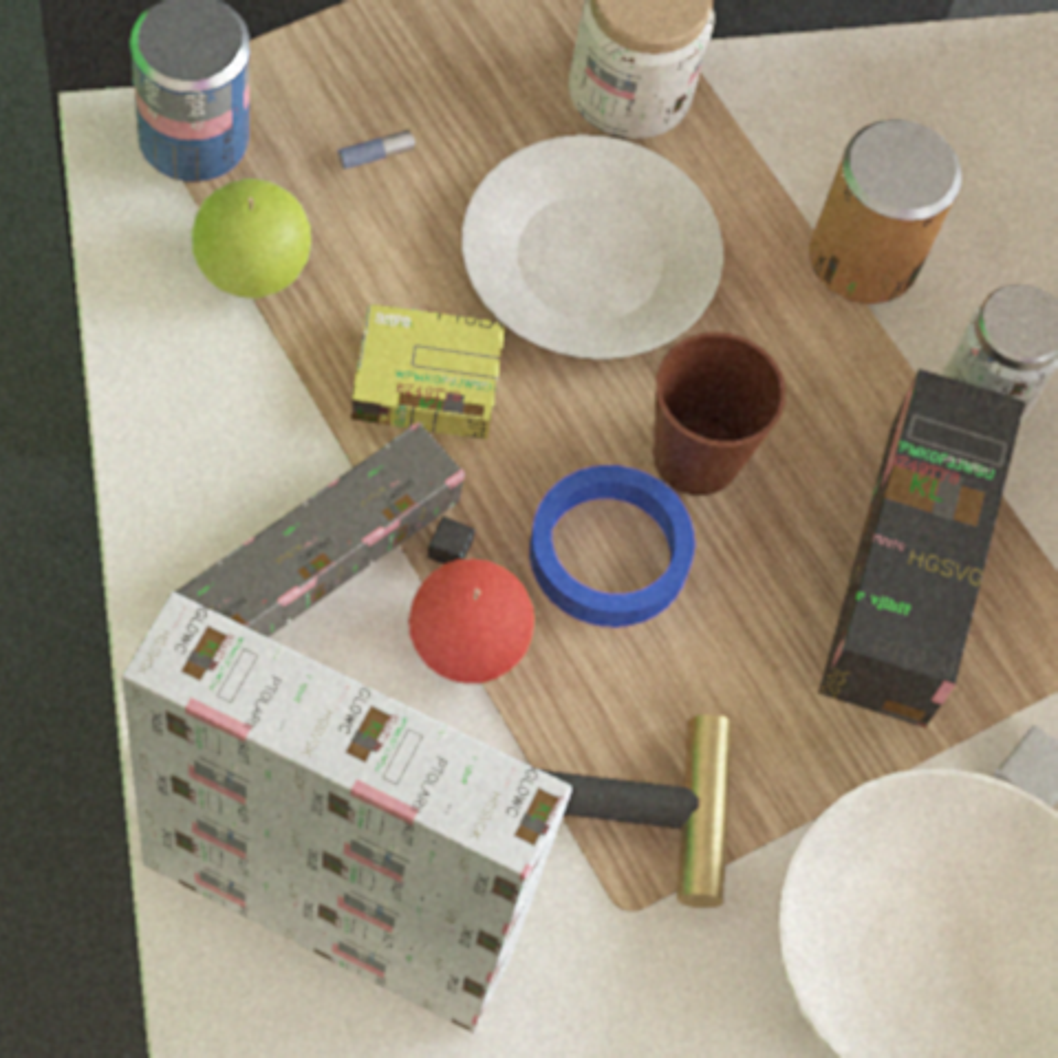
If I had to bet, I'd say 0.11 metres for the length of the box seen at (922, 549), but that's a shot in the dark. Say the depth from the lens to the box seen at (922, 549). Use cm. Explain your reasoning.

True size ≈ 21.0 cm
Opposite edges: (879, 713), (970, 383)
Size in pixels = √((970 - 879)² + (713 - 383)²) = 342 px
Focal length ≈ 2470 px
Distance = focal length · true size / size in pixels = 2470 · 21.0 / 342 = 151.7 cm
